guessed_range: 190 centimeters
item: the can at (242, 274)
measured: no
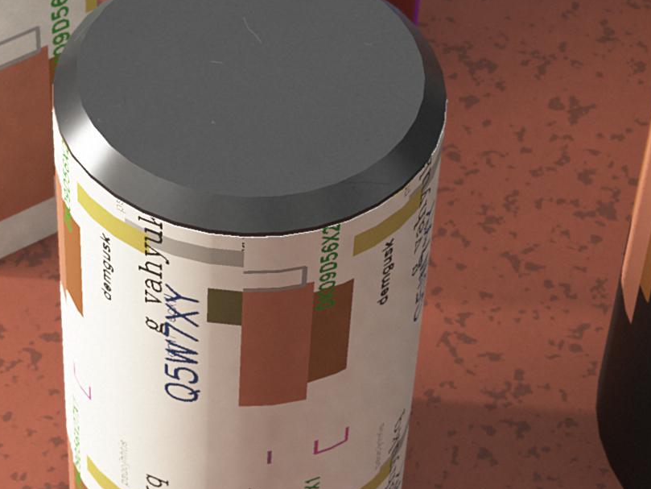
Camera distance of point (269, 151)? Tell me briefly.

Seen from the camera, point (269, 151) lies at a depth of 39.1 centimeters.

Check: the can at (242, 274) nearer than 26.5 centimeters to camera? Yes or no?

No

